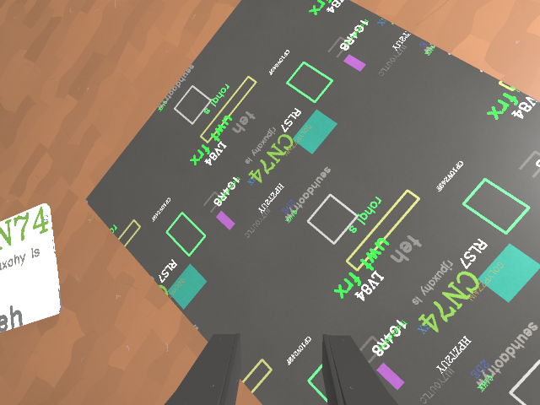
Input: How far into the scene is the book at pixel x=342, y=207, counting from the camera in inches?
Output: roughly 4.4 in
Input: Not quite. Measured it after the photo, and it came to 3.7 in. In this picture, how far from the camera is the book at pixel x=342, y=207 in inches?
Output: 3.7 in
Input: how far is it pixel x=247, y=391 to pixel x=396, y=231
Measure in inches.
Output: roughly 2.6 in
